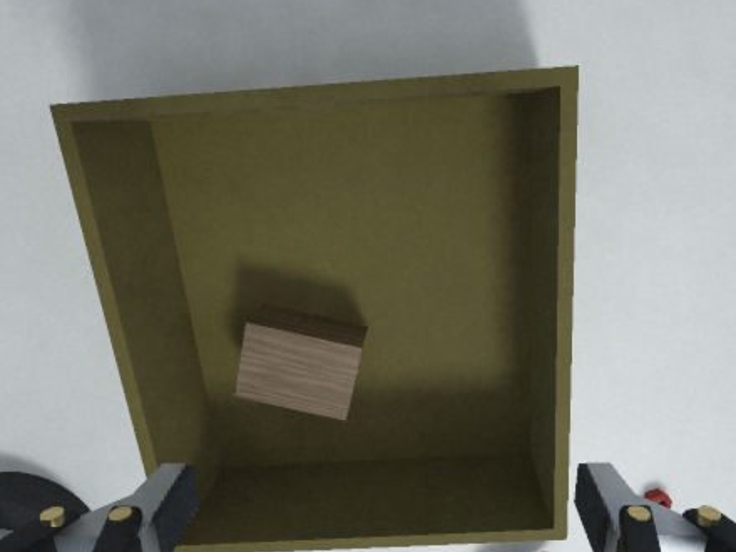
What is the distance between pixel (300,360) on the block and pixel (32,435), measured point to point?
roughly 171mm
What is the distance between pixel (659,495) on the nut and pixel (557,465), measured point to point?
roughly 108mm
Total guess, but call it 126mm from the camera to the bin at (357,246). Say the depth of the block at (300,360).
roughly 261mm
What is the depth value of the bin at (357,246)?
roughly 274mm
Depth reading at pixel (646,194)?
roughly 257mm
